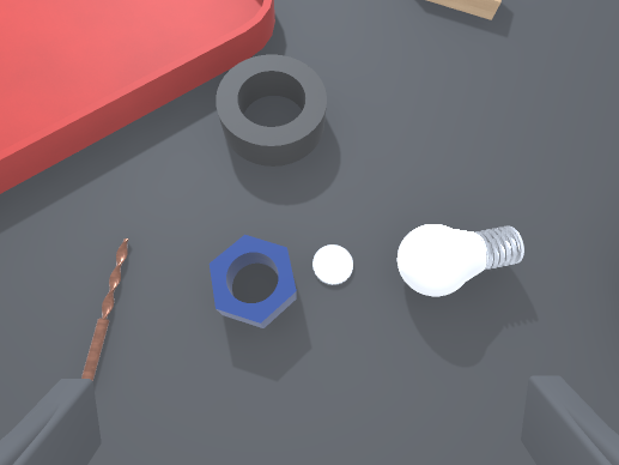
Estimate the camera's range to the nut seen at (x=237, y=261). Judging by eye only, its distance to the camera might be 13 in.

7 in

